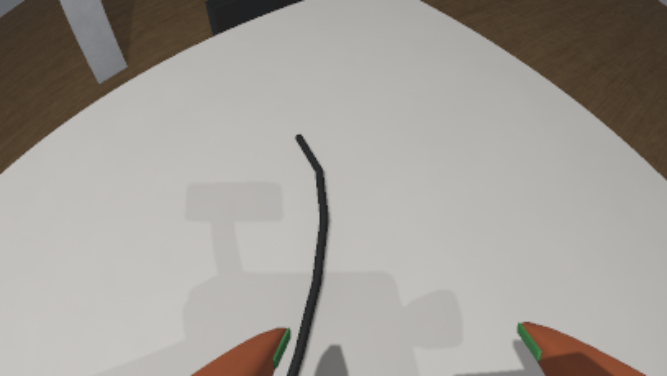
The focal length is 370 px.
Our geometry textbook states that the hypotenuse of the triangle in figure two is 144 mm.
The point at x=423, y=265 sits 231 mm from the camera.
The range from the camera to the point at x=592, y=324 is 197 mm.
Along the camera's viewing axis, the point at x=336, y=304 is 218 mm out.
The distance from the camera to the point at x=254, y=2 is 1392 mm.
